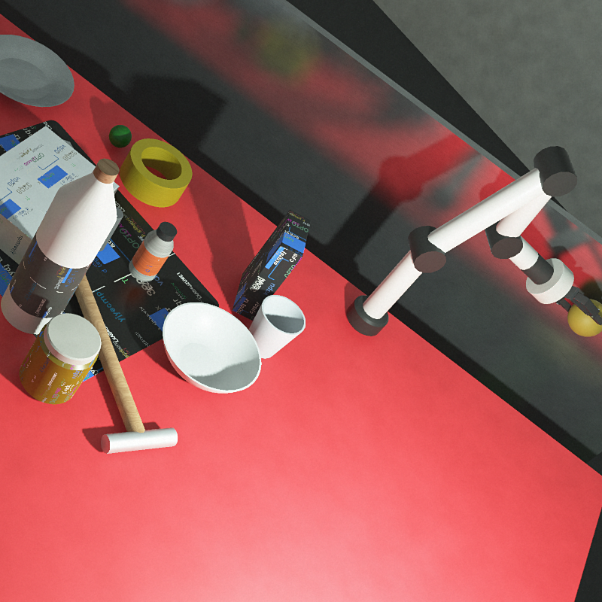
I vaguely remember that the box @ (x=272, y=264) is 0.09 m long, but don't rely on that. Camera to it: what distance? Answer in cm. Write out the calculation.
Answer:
Physical size ≈ 19.0 cm
Edge pixels: (237, 312), (306, 219)
Size in the image = √((306 - 237)² + (312 - 219)²) = 116 px
Focal length ≈ 1160 px
Depth = focal length · physical size / size in the image = 1160 · 19.0 / 116 = 190.0 cm
